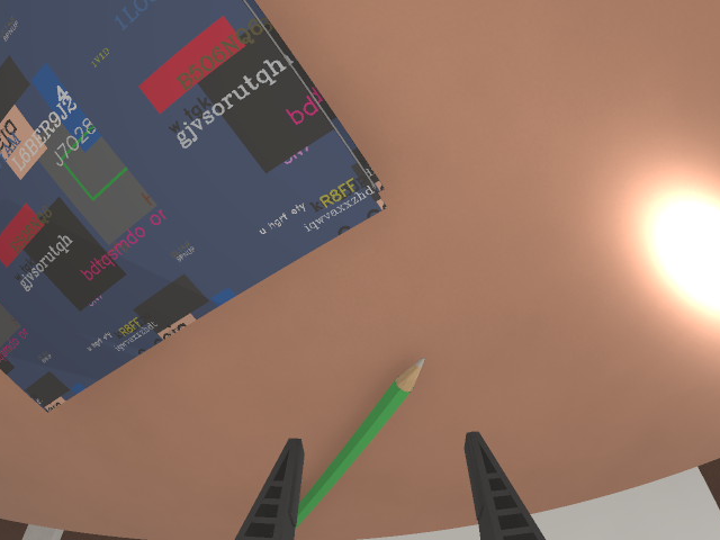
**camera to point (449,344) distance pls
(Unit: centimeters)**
14.6 centimetres.

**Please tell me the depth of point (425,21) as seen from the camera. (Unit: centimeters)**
9.7 centimetres.

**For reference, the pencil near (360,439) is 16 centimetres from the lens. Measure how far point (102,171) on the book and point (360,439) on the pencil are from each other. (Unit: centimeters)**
12 centimetres.

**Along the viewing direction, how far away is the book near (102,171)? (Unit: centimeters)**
10.2 centimetres.

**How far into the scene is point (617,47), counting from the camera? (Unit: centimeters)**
9.8 centimetres.

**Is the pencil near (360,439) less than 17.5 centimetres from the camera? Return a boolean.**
True

